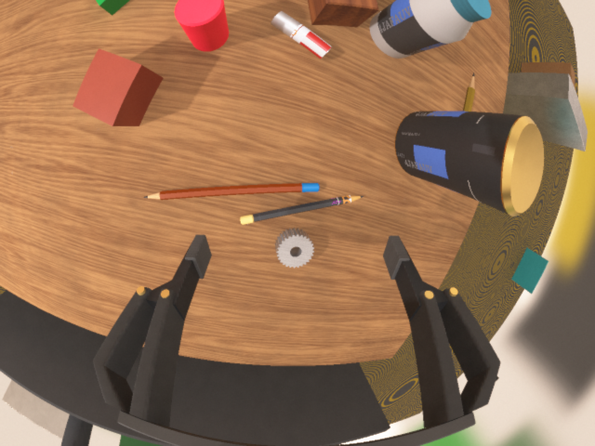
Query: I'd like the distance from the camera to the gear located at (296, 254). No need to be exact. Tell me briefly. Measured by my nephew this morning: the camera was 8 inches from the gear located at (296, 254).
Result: 8 inches from the camera.
